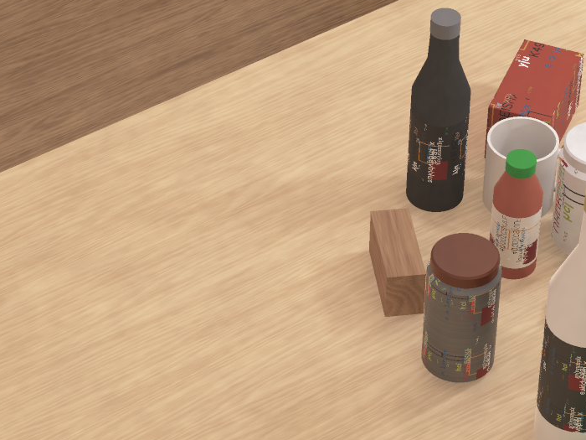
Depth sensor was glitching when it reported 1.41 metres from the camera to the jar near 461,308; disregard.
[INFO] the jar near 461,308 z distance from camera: 2.45 metres
